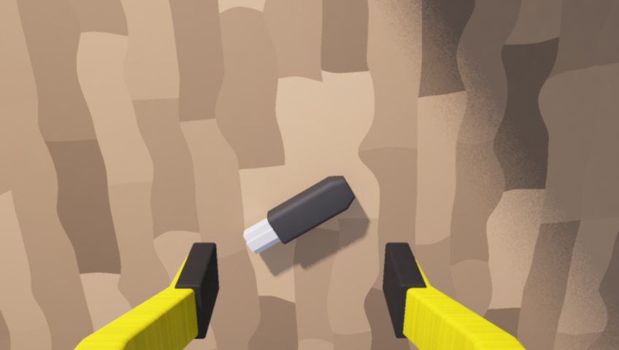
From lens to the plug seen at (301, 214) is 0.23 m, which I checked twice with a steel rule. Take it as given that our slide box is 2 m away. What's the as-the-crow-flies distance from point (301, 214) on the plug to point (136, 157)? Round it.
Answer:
Straight-line distance, point (301, 214) on the plug to point (136, 157): 0.08 m.
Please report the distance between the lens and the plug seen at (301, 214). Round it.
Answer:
The camera is separated from the plug seen at (301, 214) by 0.23 m.
